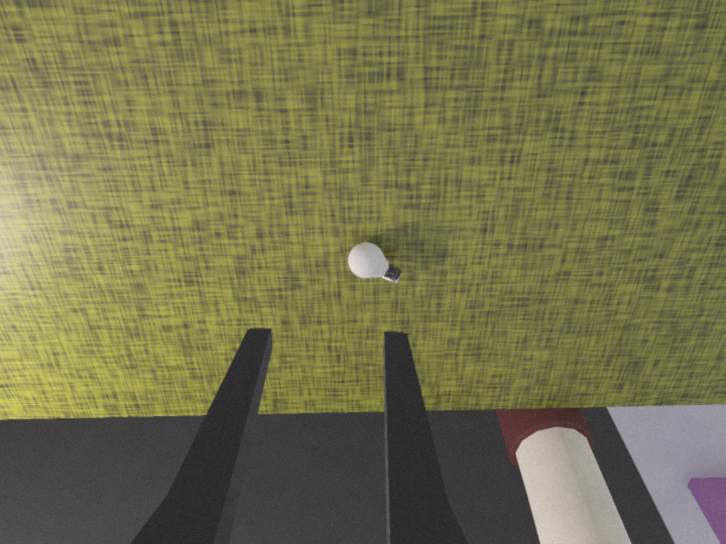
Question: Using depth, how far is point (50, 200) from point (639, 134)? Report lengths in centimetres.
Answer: 46.2 cm

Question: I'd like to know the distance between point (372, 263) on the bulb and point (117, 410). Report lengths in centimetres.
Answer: 33 cm

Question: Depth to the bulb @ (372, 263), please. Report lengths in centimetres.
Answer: 45.2 cm

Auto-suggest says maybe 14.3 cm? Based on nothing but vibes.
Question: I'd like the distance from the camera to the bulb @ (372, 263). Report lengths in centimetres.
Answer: 45.2 cm

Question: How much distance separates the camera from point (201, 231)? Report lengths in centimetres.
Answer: 46.4 cm

